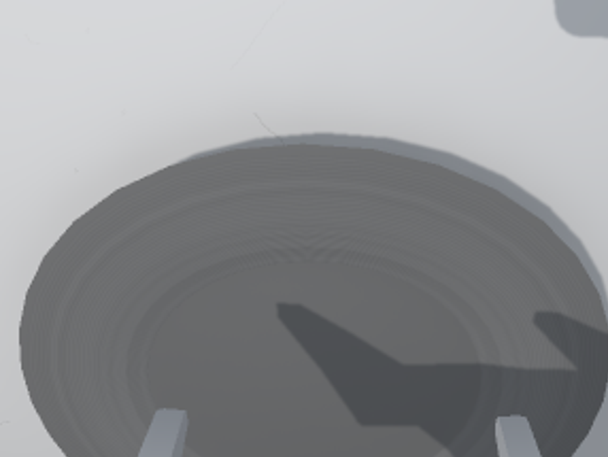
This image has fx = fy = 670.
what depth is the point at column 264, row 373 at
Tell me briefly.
Around 0.228 meters.
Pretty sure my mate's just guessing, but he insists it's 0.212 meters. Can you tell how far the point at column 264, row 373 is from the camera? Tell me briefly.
Approximately 0.228 meters.
